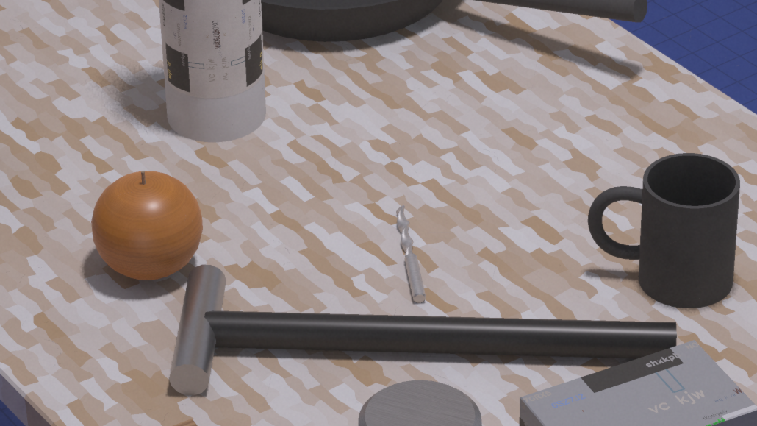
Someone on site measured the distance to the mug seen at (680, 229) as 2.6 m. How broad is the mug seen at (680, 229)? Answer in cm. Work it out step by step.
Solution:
Distance from the camera = 260.0 cm, as given
Edges: (588, 223), (735, 233)
Size in pixels = √((735 - 588)² + (233 - 223)²) = 147 px
Focal length ≈ 2780 px
Actual size = distance from the camera × size in pixels / focal length = 260.0 × 147 / 2780 = 13.7 cm
